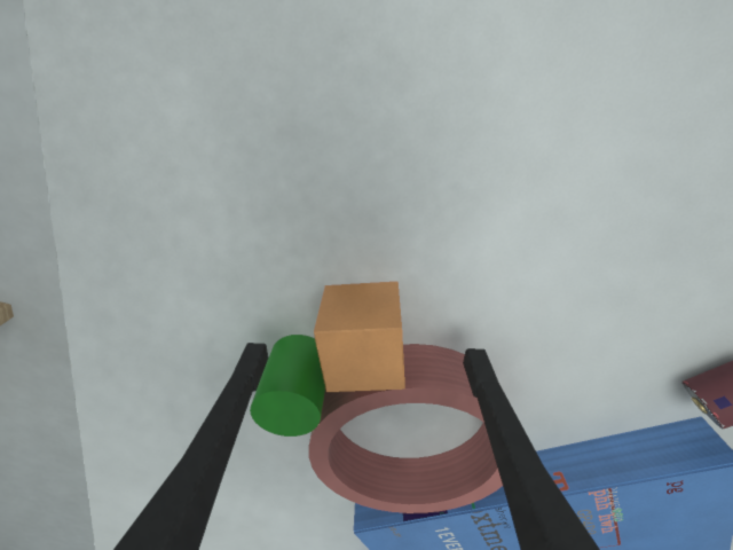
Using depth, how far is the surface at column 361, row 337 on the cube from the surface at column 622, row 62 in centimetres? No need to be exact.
11 cm.
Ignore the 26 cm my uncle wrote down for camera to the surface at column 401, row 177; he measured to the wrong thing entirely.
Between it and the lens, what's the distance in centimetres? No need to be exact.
11 cm.
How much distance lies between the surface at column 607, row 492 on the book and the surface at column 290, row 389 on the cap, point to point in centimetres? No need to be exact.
16 cm.
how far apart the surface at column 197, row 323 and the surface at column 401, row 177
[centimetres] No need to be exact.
10 cm.
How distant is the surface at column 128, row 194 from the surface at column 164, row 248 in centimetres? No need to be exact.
2 cm.
